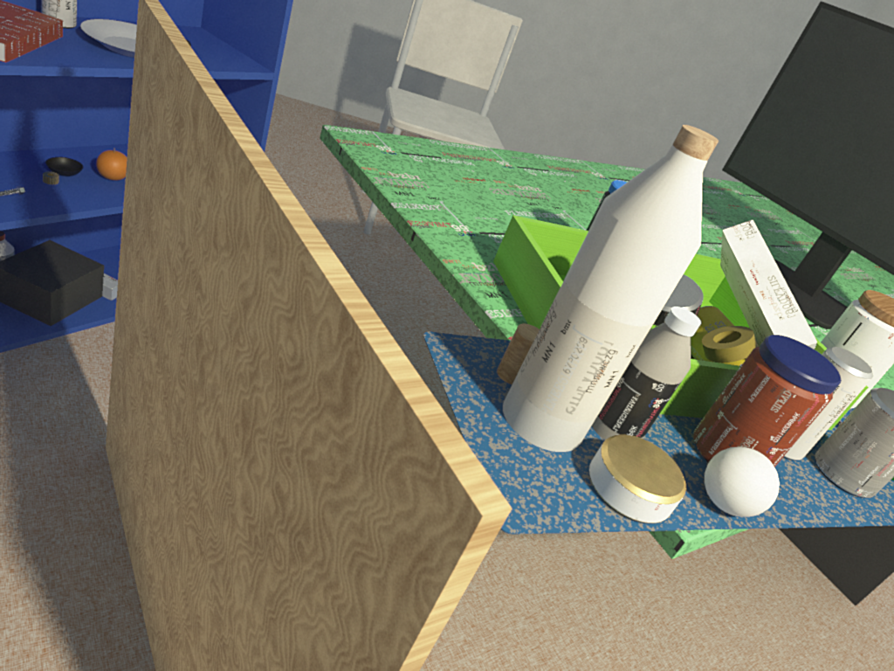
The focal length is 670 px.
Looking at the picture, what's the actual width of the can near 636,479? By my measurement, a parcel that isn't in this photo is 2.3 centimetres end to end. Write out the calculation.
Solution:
Distance ≈ 60.9 cm
Edge pixels: (598, 450), (674, 507)
Apparent size = √((674 - 598)² + (507 - 450)²) = 95 px
True size = distance · apparent size / focal length = 60.9 · 95 / 670 = 8.6 cm
